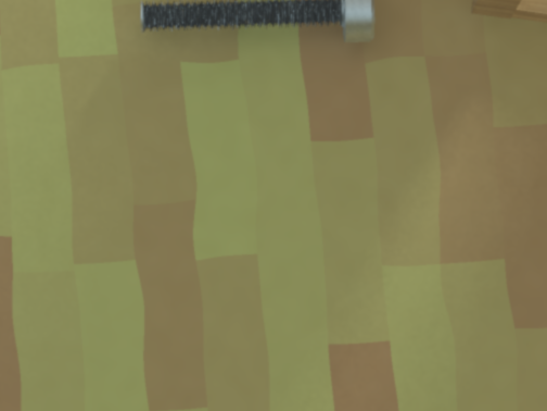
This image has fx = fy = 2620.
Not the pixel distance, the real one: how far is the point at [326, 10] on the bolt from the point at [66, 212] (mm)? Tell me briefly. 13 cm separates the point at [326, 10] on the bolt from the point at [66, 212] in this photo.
Straight line: 130mm.
